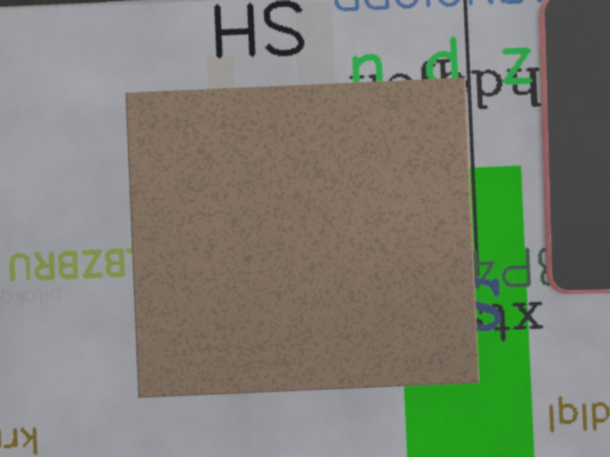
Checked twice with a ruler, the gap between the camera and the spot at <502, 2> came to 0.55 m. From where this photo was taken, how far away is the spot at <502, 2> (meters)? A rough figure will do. 0.55 m
